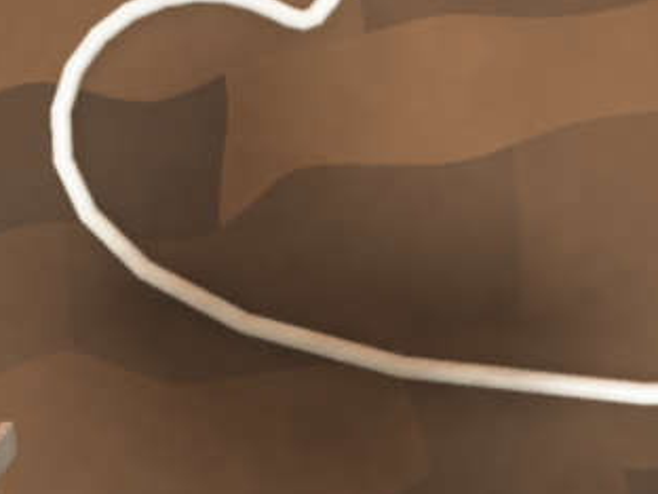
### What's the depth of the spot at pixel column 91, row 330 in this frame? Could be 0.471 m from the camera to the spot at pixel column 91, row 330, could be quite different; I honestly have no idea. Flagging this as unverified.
~0.258 m

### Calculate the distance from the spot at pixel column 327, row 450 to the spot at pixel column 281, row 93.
~0.11 m

